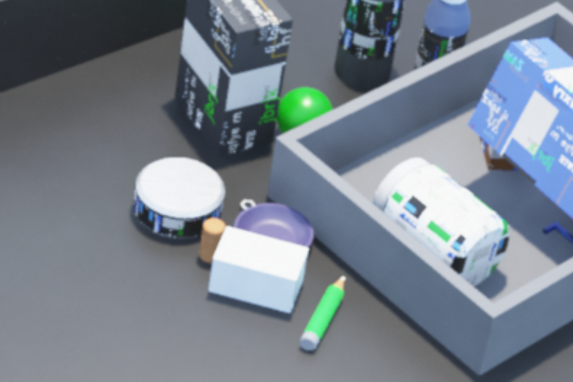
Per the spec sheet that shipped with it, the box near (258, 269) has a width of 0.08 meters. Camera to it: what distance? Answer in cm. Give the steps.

Actual size = 8.0 cm, as given
Edges: (213, 257), (300, 281)
Size in pixels = √((300 - 213)² + (281 - 257)²) = 90 px
Focal length ≈ 2610 px
Depth = focal length × actual size / size in pixels = 2610 × 8.0 / 90 = 232.0 cm
